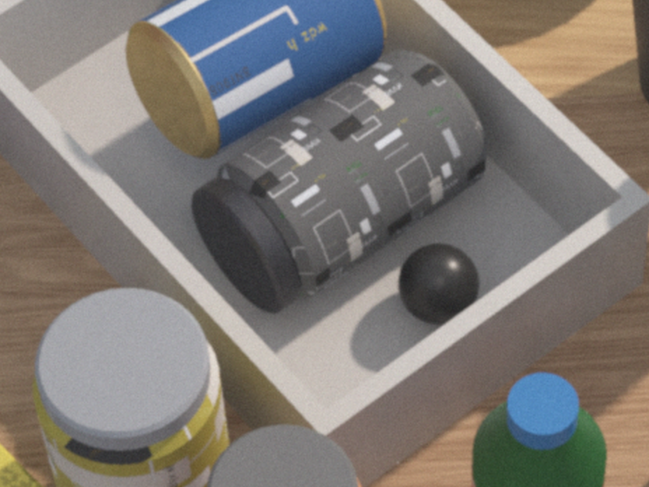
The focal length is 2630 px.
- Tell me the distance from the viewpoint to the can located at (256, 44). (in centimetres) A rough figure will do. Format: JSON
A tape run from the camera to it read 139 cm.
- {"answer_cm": 139}
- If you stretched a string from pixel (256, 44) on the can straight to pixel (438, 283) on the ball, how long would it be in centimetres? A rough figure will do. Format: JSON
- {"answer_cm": 16}
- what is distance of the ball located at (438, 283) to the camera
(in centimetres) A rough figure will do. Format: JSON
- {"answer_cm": 140}
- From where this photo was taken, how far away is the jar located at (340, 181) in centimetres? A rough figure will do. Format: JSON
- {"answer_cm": 139}
